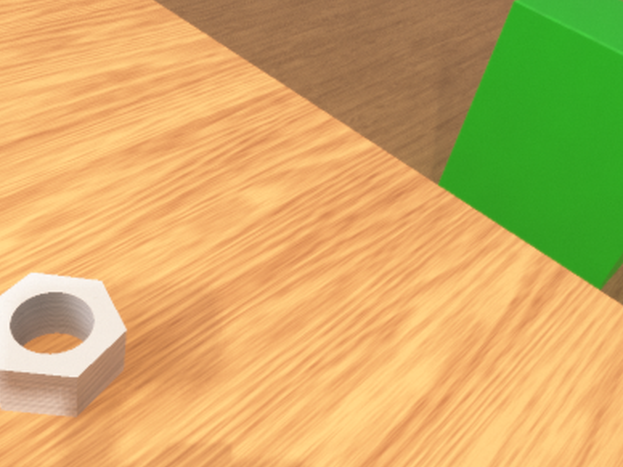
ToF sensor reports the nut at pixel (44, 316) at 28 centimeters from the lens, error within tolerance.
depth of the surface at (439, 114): 255 centimeters
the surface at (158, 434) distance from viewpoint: 26.6 centimeters
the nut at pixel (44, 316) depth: 28 centimeters
